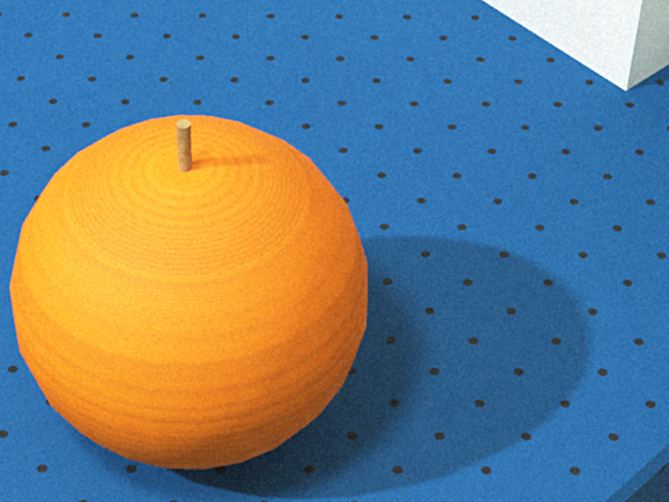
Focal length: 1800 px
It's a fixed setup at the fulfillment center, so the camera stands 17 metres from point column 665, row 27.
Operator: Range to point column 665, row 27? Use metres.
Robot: About 0.435 metres, going by the photo. Is 17 metres a typo?
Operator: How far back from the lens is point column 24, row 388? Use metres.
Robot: 0.365 metres.
